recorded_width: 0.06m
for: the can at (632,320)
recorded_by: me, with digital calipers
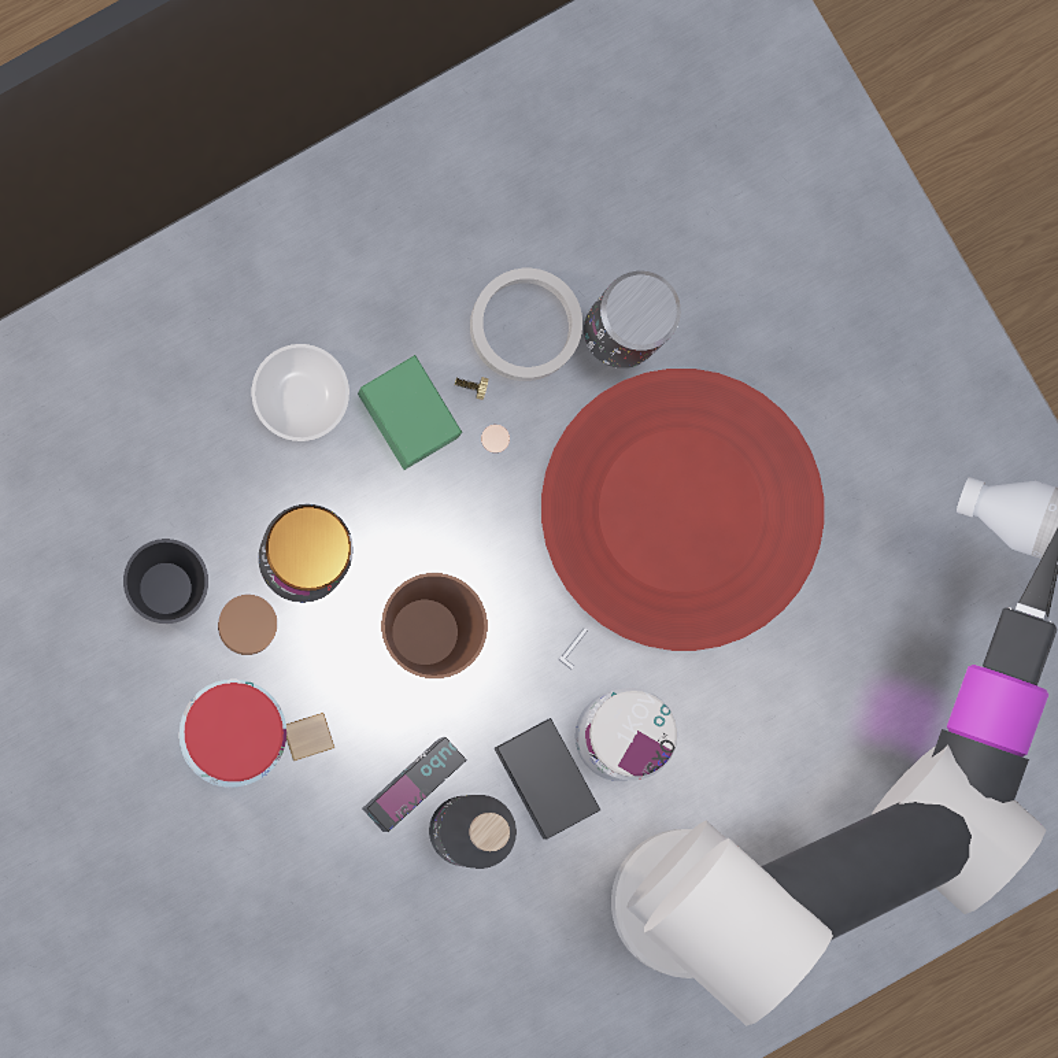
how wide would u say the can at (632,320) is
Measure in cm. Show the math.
Physical size ≈ 6.0 cm, as given
No estimate is needed, so the answer is 6.0 cm.
